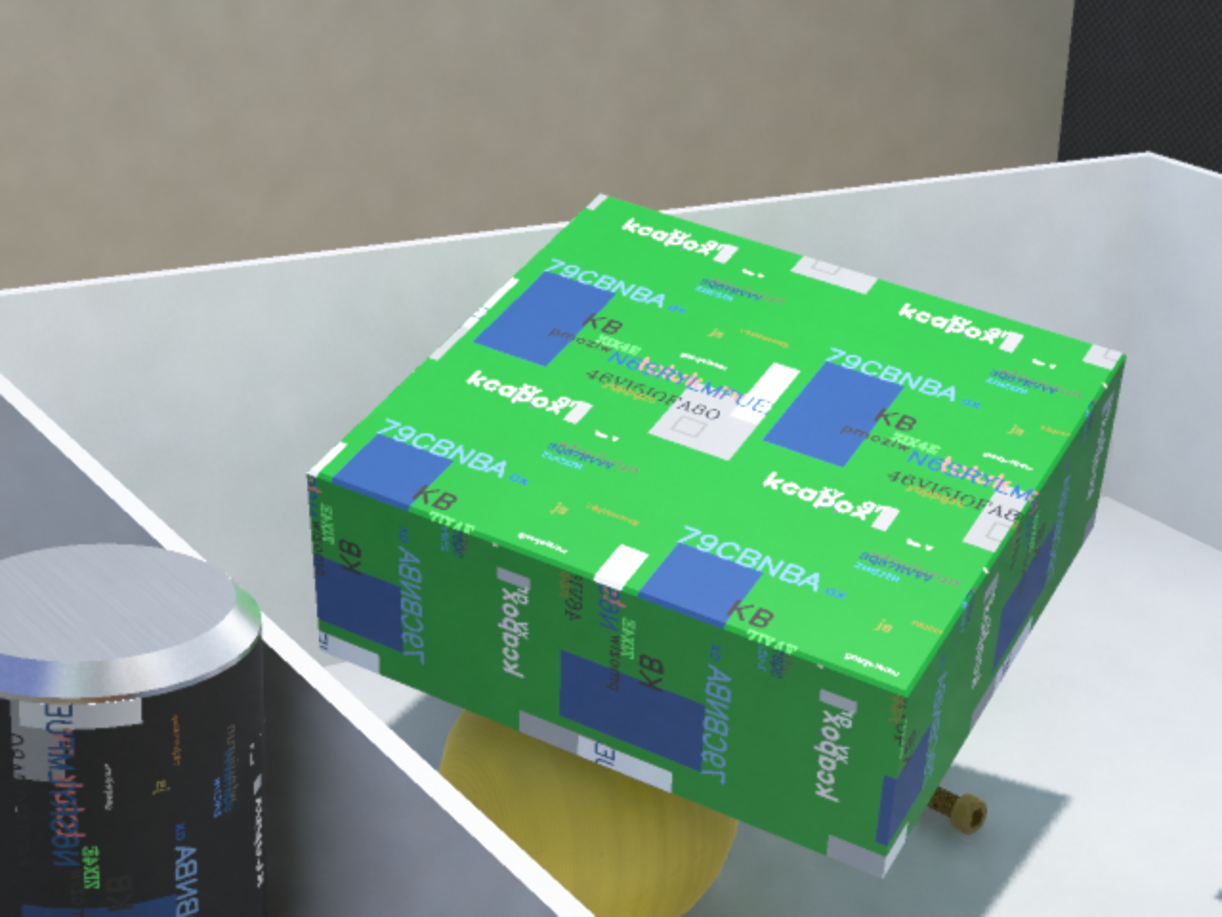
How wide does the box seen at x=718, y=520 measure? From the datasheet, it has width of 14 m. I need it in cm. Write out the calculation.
14 m can't be right, so I'll go by the picture.
Depth ≈ 50.0 cm
Edge pixels: (409, 375), (1032, 628)
Apparent size = √((1032 − 409)² + (628 − 375)²) = 672 px
Focal length ≈ 2350 px
Physical size = depth × apparent size / focal length = 50.0 × 672 / 2350 = 14.3 cm
